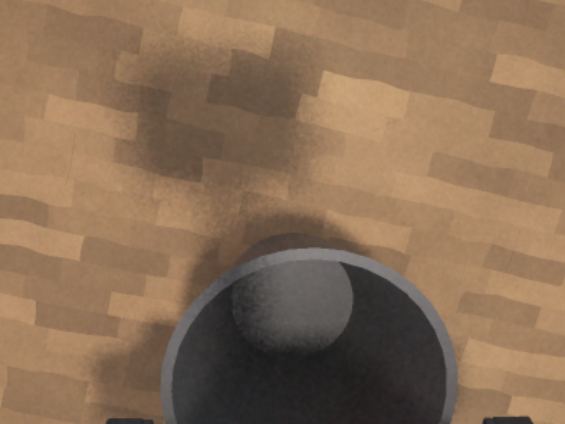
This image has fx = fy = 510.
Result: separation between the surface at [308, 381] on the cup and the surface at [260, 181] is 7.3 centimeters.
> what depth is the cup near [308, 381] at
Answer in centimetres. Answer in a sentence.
The cup near [308, 381] has a depth from the camera of 17.8 centimeters.
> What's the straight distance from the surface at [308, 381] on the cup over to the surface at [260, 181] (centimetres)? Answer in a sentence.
Taking depth into account, the surface at [308, 381] on the cup and the surface at [260, 181] are 7.3 centimeters apart.
